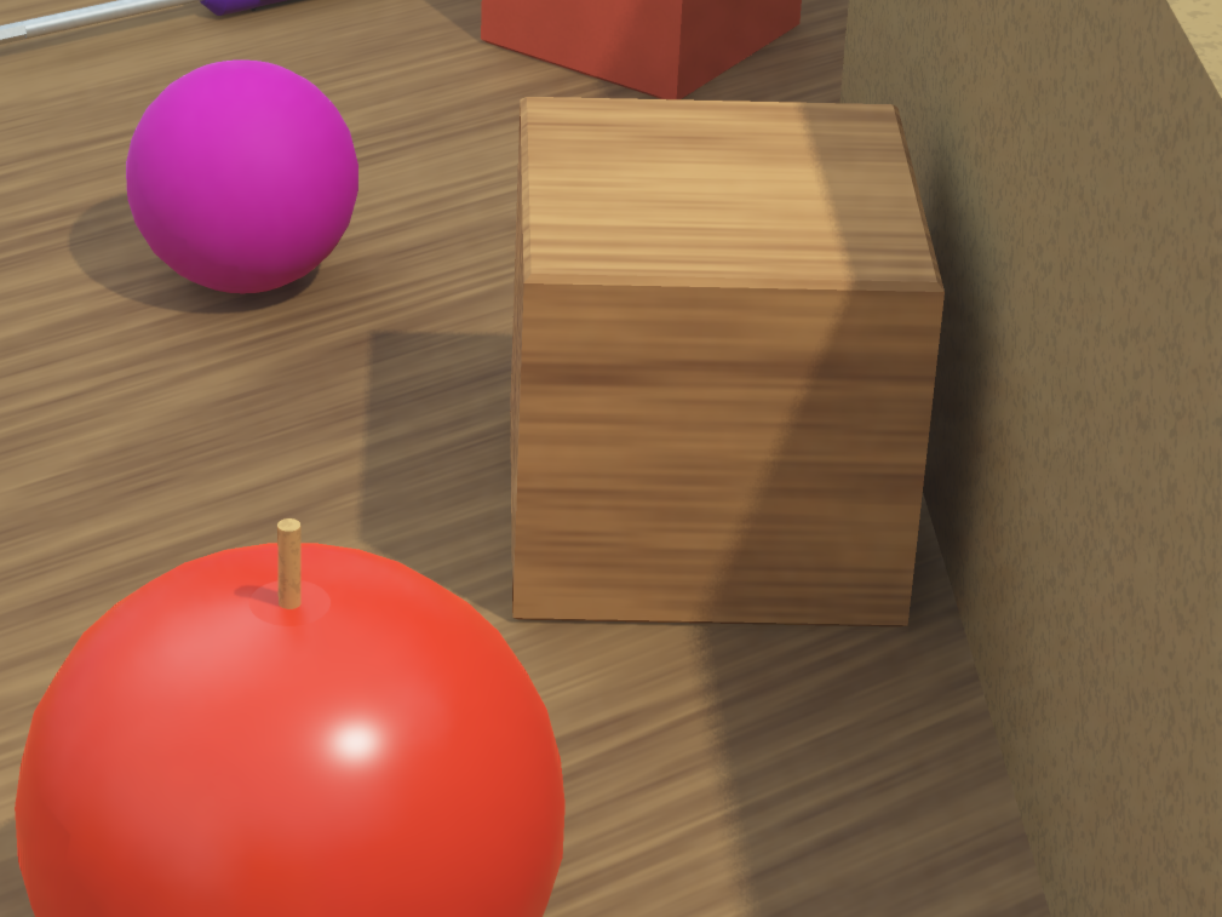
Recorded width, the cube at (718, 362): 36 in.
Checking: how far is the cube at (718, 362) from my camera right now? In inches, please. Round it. About 17 in
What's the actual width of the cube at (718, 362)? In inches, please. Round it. 36 in can't be right. It looks like about 2 in.
